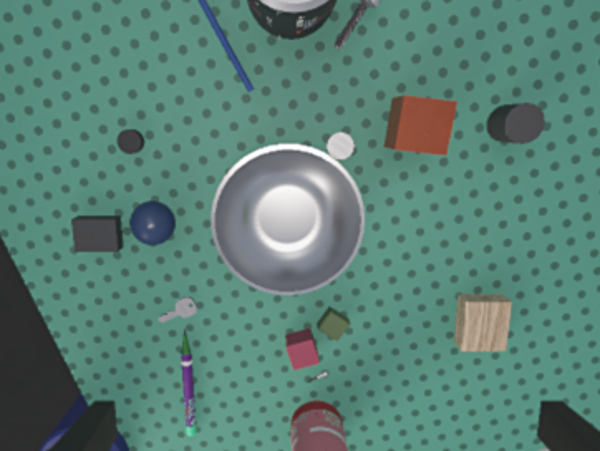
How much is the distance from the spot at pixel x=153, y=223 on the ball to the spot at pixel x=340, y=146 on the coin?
Estimated: 0.176 m.

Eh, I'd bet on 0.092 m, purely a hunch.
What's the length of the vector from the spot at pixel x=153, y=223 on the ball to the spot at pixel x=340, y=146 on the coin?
Around 0.176 m, point to point.

